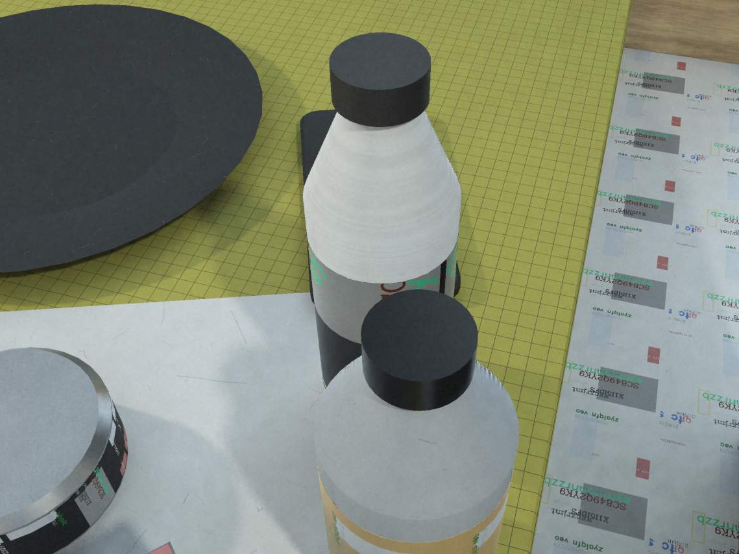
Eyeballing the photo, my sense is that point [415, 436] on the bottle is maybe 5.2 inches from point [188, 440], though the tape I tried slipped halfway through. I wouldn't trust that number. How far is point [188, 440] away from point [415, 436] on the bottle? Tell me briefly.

Roughly 6.6 inches.

